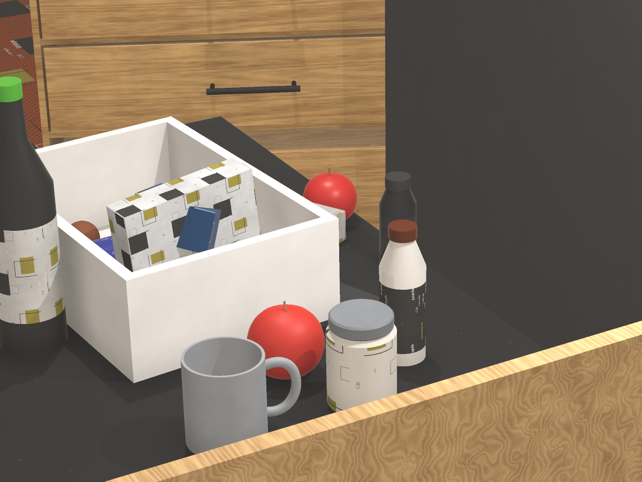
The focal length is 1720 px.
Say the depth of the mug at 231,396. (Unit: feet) 5.4 feet
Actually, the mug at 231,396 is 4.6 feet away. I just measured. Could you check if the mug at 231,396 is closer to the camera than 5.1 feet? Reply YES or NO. YES
